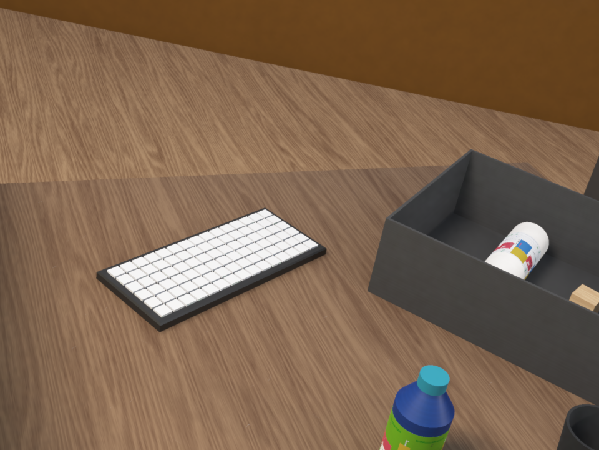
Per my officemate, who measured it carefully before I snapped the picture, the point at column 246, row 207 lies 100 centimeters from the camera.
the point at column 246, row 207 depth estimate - 100 centimeters
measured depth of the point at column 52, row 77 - 262 centimeters
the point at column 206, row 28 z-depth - 299 centimeters
